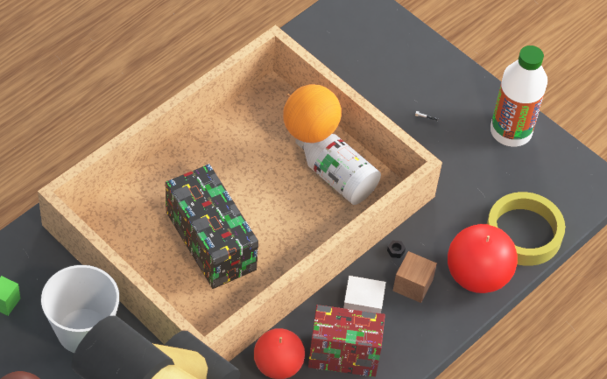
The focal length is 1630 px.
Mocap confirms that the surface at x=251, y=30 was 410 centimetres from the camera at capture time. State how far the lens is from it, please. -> 410 centimetres
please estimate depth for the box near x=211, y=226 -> 239 centimetres
